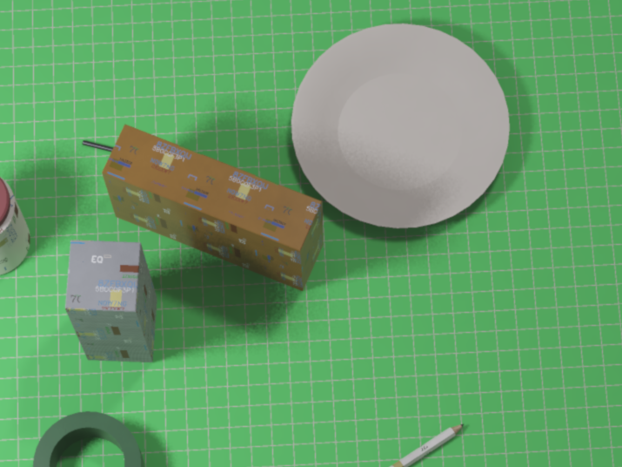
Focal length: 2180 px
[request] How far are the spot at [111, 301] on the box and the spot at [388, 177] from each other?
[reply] About 1.3ft.
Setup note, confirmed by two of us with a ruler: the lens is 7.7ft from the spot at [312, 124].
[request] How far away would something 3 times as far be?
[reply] 23.1ft.
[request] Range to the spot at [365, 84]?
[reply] About 7.8ft.
